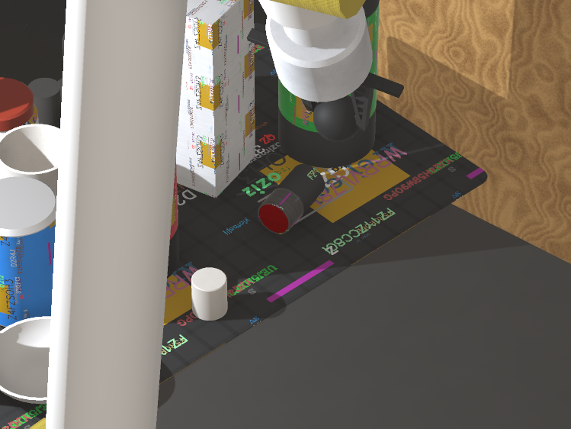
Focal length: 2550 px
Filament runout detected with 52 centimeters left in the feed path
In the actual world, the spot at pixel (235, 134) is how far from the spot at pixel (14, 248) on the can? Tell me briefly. Around 27 centimeters, point to point.
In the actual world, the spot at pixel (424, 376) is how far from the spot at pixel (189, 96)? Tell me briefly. Approximately 32 centimeters.
